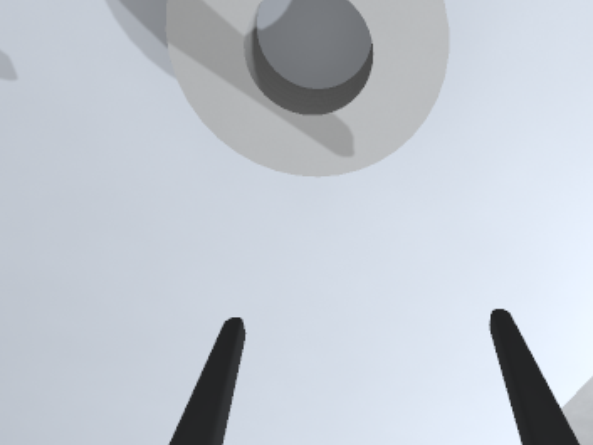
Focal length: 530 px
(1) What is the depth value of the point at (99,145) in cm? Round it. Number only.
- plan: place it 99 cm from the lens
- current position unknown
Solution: 18
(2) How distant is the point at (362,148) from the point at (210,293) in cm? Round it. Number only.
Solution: 9
